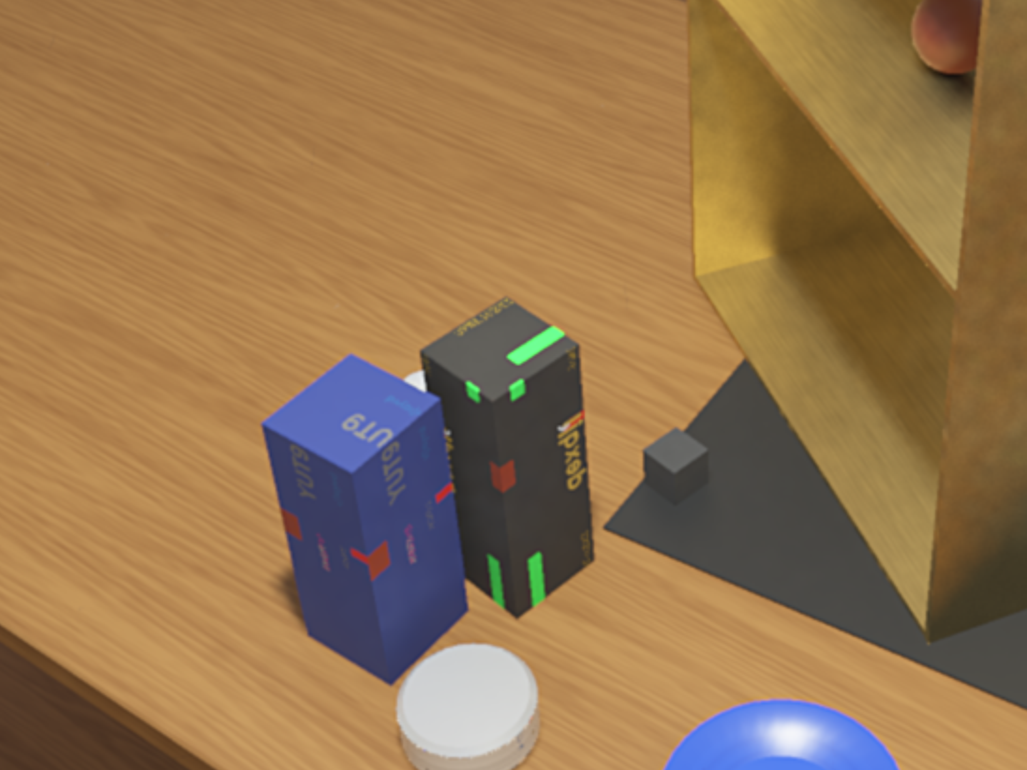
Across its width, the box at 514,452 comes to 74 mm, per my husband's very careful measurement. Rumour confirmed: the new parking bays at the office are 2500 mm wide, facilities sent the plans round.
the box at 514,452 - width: 74 mm
